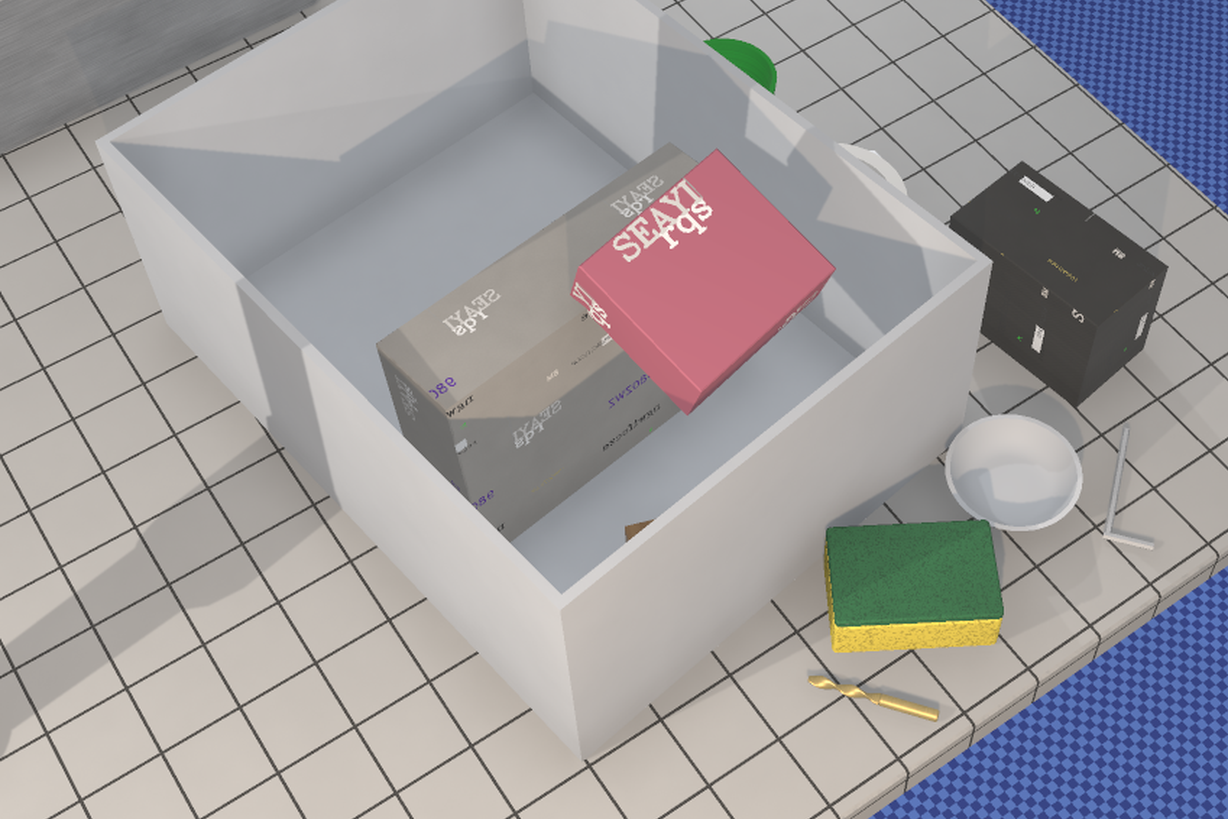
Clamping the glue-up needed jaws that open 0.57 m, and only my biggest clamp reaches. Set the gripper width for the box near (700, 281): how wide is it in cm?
10.9

